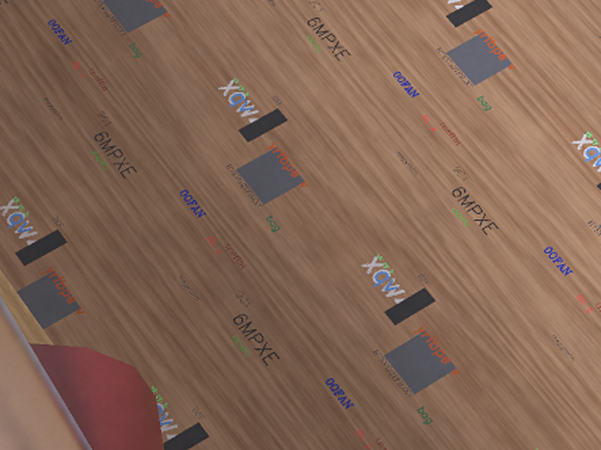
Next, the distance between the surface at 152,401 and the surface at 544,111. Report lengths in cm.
100.7 centimeters
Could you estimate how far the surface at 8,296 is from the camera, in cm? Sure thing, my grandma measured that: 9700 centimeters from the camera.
9700 centimeters can't be right. It looks like about 90.2 centimeters.
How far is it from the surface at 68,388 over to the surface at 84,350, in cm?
1.6 centimeters
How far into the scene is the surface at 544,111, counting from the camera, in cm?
171.8 centimeters
